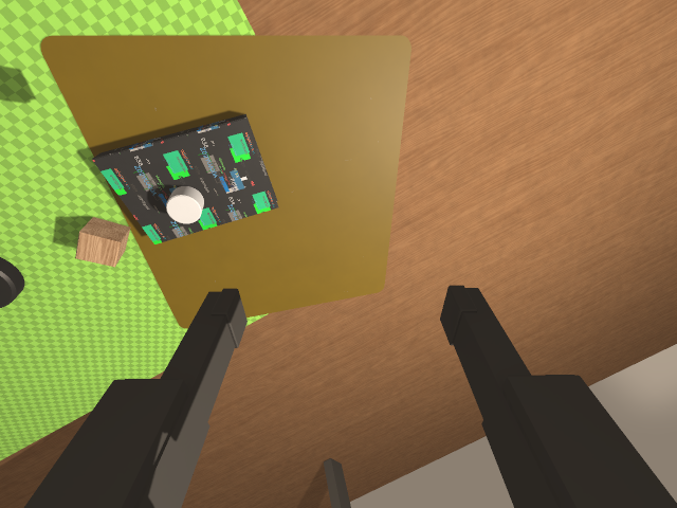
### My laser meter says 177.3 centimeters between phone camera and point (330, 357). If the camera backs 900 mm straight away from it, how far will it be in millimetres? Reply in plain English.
Going by the figure you gave, it's 2673 mm.

